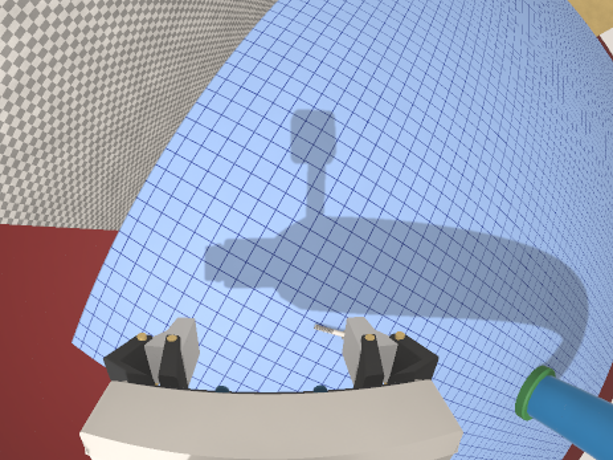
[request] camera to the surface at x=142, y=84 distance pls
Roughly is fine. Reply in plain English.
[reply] Roughly 22 inches from the viewpoint.
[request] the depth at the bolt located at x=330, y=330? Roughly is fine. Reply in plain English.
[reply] Approximately 10 inches.
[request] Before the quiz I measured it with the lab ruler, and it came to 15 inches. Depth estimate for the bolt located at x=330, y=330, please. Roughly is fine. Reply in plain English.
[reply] Depth: 15 inches.
